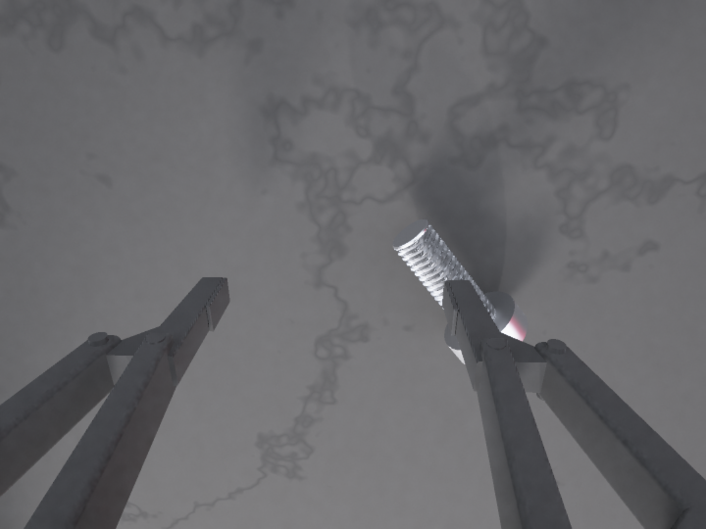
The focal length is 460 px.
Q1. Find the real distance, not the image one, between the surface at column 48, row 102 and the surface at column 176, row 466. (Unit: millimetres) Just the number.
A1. 181

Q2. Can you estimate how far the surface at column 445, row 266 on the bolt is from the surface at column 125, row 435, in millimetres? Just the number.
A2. 109

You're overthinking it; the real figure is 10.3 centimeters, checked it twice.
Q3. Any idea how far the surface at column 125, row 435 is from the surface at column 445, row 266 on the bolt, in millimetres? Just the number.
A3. 103

